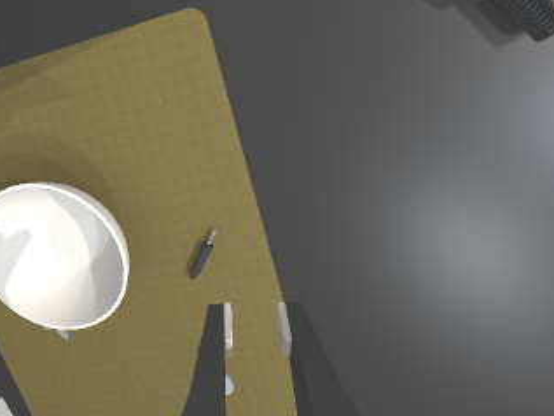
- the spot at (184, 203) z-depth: 341mm.
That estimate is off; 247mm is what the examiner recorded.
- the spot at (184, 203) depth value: 247mm.
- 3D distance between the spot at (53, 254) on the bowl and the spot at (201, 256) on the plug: 99mm.
